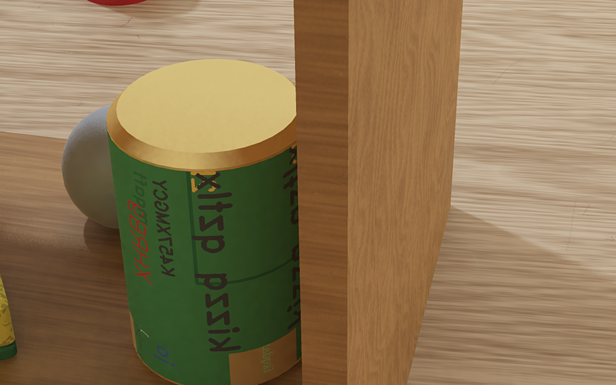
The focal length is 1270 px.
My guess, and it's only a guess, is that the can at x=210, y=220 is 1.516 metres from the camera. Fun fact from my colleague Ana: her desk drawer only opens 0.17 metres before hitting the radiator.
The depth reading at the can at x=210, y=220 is 0.44 metres.
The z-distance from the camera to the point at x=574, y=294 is 0.557 metres.
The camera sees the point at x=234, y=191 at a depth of 0.435 metres.
